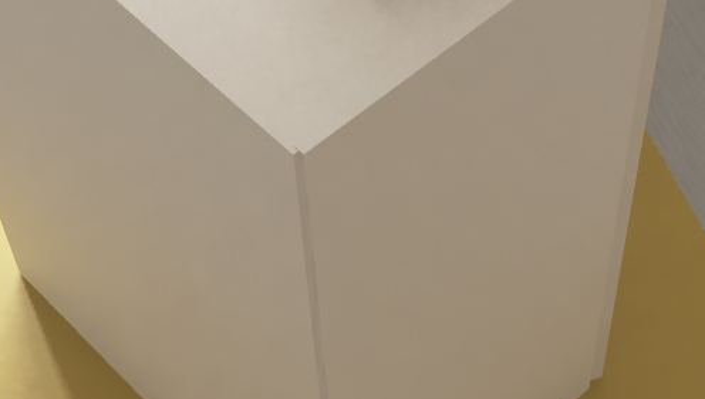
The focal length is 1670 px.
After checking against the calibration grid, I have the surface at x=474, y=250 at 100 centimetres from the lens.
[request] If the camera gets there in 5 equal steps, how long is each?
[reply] 20 centimetres.
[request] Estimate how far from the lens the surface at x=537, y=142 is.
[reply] Roughly 96.9 centimetres.
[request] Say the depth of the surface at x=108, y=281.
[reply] Roughly 120.4 centimetres.
